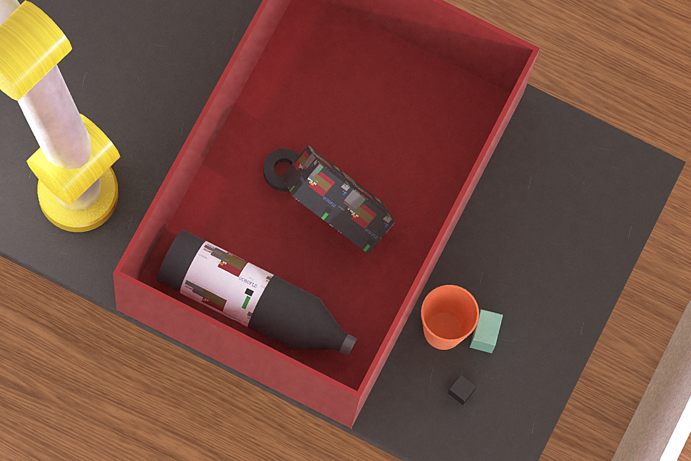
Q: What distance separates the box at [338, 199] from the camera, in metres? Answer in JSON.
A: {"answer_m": 4.16}
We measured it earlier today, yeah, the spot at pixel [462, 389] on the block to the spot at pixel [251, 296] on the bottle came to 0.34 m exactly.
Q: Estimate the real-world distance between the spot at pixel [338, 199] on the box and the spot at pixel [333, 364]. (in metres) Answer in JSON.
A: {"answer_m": 0.25}
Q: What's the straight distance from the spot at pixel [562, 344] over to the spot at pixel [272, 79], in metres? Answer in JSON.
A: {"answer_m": 0.59}
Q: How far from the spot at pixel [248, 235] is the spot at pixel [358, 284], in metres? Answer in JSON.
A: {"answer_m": 0.18}
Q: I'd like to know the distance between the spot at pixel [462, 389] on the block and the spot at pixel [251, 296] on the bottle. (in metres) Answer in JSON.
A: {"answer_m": 0.34}
